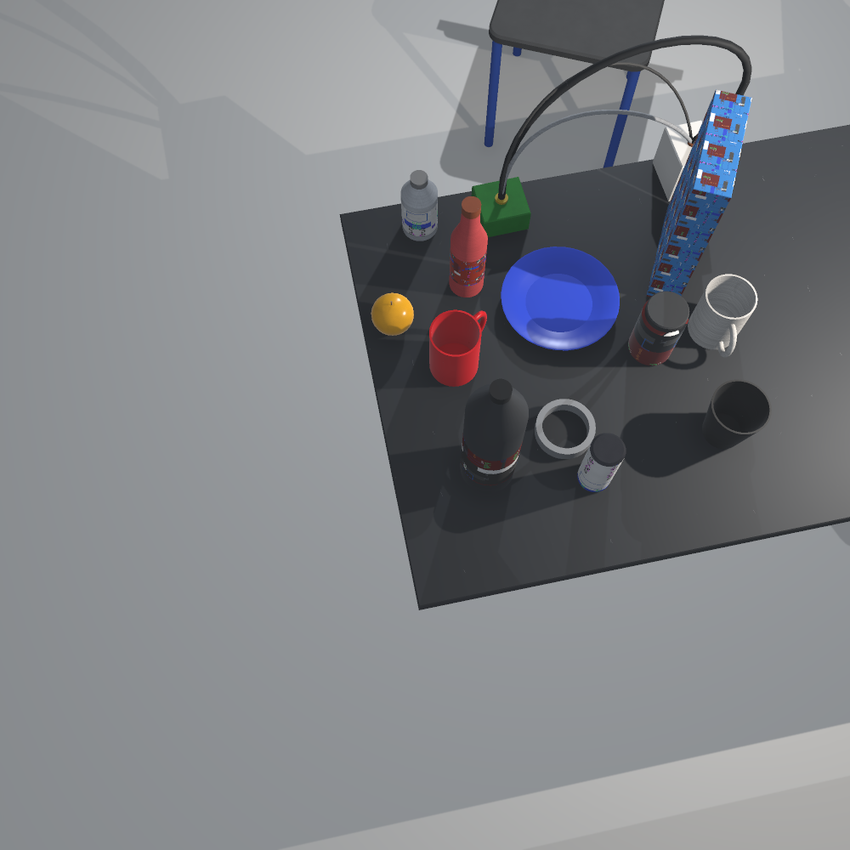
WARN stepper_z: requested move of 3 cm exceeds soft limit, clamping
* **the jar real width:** 7 cm
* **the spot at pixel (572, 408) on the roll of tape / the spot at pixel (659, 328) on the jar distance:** 19 cm
